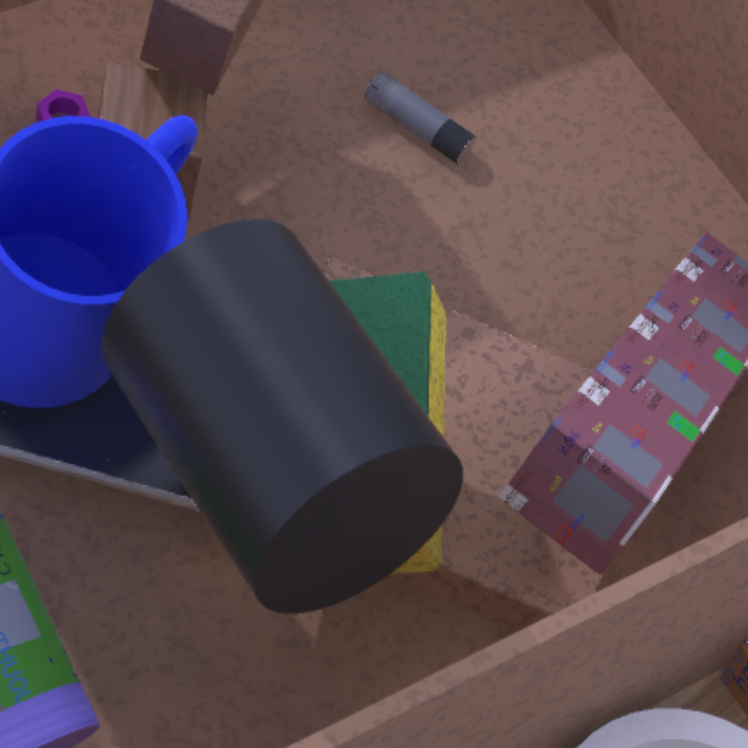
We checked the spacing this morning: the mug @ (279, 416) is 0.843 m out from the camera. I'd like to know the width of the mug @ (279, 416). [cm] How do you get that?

Distance from the camera = 84.3 cm (your figure)
Opposite edges: (183, 480), (374, 344)
Size in the image = √((374 - 183)² + (480 - 344)²) = 234 px
Focal length ≈ 2650 px
Actual size = distance from the camera × size in the image / focal length = 84.3 × 234 / 2650 = 7.4 cm
